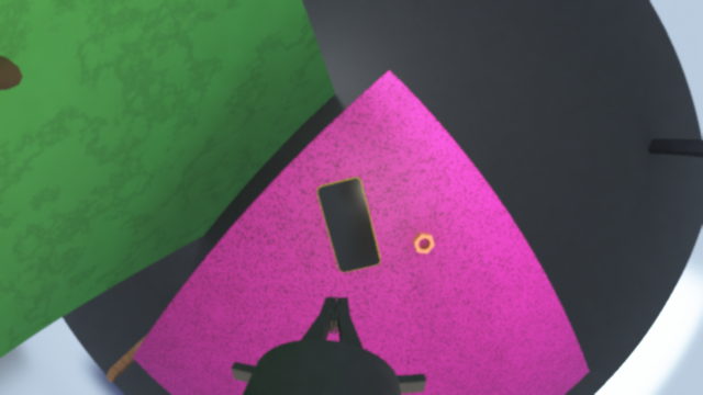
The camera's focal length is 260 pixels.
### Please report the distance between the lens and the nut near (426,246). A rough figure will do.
17 inches

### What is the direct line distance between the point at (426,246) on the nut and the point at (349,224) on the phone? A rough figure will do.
5 inches

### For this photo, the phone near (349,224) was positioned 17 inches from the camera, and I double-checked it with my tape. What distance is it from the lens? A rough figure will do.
17 inches

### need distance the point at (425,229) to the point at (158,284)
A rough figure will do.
79 inches

